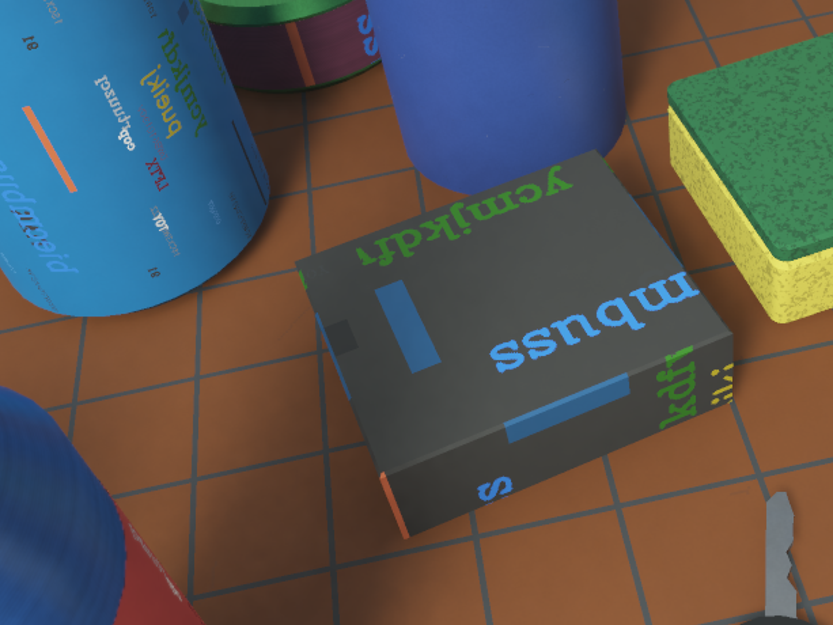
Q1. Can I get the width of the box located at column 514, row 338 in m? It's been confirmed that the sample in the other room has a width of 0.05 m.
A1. 0.09 m

